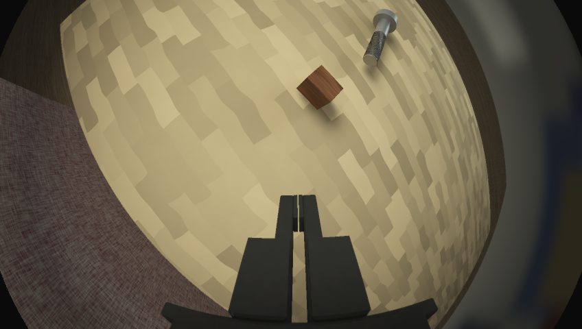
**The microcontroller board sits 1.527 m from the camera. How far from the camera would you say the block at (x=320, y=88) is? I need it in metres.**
I'd say 0.165 m.

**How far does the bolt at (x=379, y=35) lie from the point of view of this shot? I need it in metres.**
About 0.197 m.

